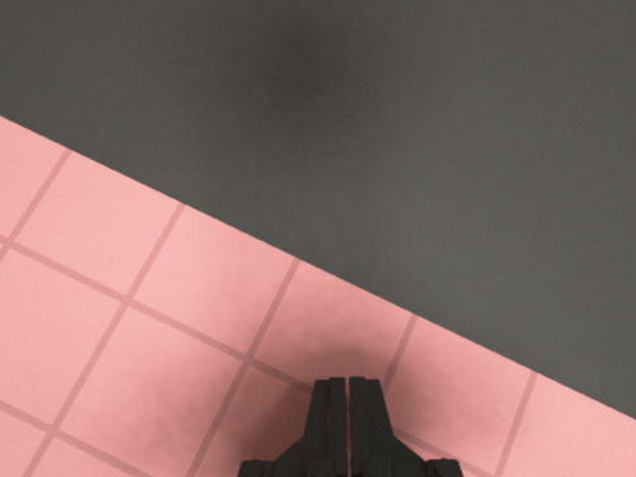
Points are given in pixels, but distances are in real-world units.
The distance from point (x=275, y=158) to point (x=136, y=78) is 6 cm.
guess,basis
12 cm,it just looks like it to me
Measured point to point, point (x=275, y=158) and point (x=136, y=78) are 6 cm apart.
